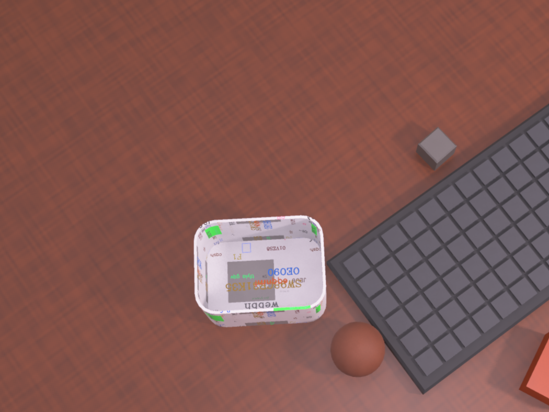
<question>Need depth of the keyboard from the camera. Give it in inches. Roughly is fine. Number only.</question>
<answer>31</answer>
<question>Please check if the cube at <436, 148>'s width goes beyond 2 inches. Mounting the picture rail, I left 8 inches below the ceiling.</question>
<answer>nope</answer>
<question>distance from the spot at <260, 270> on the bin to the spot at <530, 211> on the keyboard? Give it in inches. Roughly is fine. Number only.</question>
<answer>9</answer>
